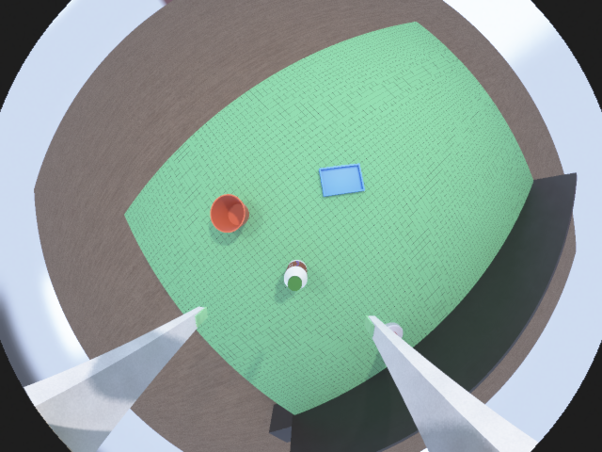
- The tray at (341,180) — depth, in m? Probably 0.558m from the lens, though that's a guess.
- Depth: 0.52m.
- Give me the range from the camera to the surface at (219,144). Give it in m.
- It's roughly 0.526m from the lens.
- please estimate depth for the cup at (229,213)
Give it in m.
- Somewhere near 0.526m.
